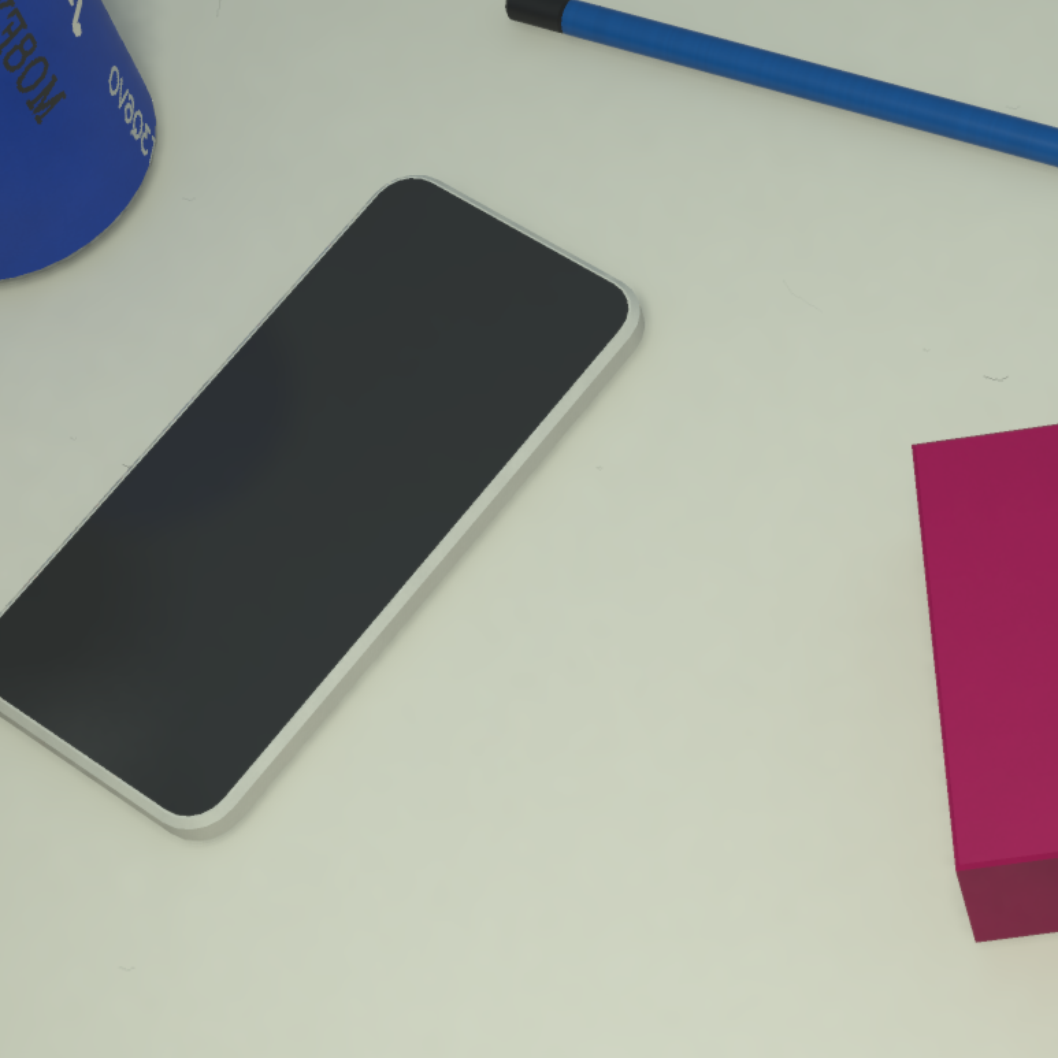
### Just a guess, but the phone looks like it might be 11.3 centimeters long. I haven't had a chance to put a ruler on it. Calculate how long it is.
It comes to about 14.2 centimeters.

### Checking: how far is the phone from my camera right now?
67.5 centimeters from the camera.

